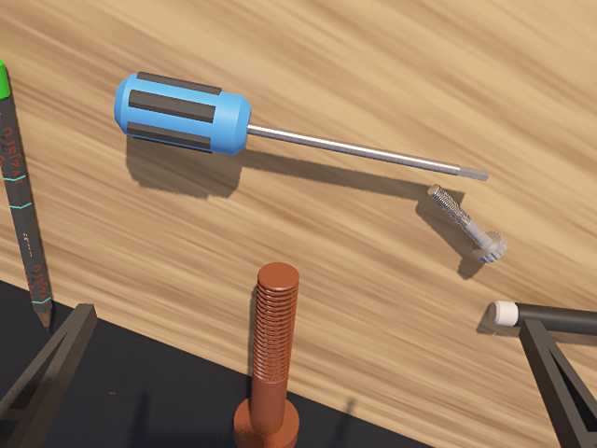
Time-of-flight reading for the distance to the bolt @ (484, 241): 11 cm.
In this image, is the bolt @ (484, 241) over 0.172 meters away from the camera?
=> no
